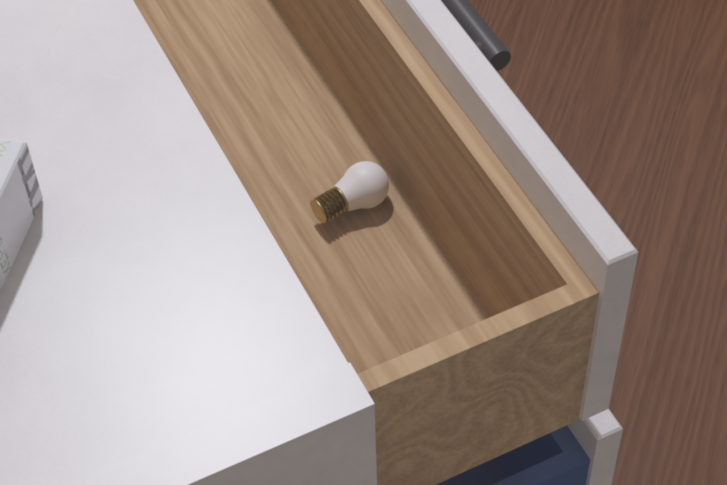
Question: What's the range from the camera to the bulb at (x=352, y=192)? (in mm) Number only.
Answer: 636

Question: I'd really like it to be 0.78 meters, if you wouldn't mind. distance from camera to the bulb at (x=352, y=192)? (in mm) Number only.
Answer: 636

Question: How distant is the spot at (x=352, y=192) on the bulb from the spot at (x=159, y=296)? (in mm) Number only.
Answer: 173

